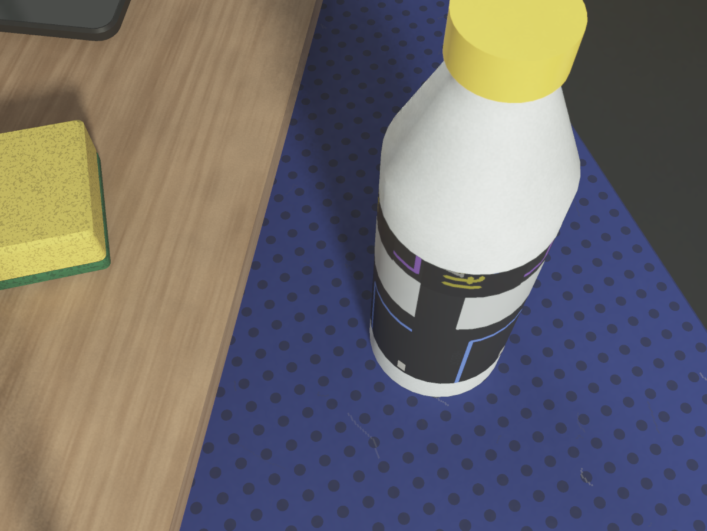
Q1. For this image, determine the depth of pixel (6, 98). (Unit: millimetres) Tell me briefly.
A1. Pixel (6, 98) is at a depth of 356 mm.

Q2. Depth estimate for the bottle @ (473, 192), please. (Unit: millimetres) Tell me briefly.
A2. Measured from the camera, the bottle @ (473, 192) is 187 mm away.

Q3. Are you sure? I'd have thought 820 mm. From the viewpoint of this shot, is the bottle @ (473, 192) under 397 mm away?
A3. yes

